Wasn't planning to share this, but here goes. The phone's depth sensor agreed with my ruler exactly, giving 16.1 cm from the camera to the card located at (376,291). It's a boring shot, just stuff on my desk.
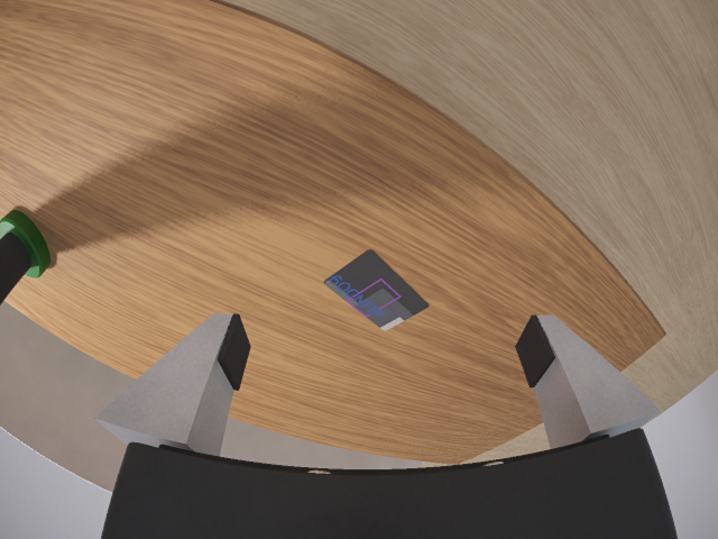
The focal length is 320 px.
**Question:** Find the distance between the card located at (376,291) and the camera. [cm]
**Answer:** 16.1

